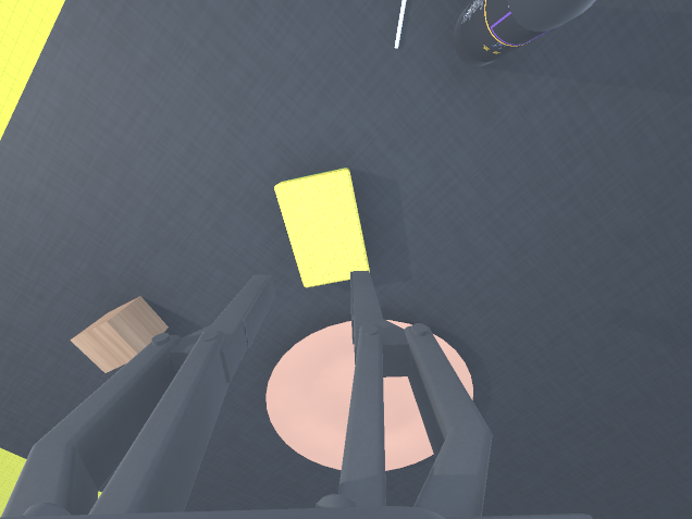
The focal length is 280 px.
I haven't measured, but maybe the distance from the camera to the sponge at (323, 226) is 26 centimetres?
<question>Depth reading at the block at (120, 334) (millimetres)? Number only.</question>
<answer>268</answer>
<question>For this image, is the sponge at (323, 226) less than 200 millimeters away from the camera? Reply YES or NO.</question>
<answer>NO</answer>
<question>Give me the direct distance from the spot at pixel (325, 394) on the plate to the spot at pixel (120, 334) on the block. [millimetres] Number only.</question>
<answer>228</answer>
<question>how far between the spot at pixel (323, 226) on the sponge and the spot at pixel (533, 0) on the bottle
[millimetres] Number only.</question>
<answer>187</answer>
